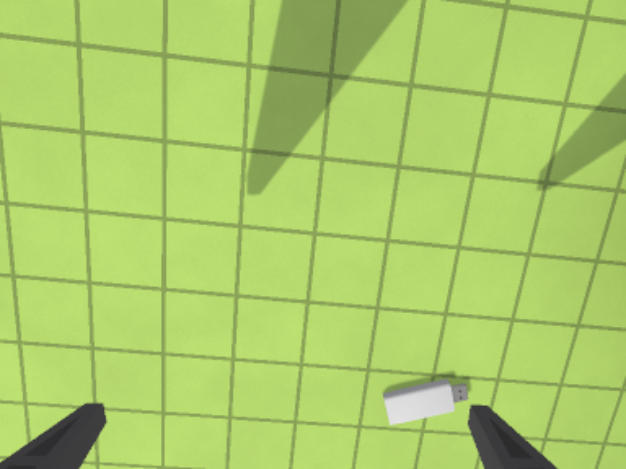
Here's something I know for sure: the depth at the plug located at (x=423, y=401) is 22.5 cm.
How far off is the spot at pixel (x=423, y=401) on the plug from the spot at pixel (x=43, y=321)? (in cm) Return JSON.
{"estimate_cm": 18.7}
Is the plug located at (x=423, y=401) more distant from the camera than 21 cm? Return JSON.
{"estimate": true}
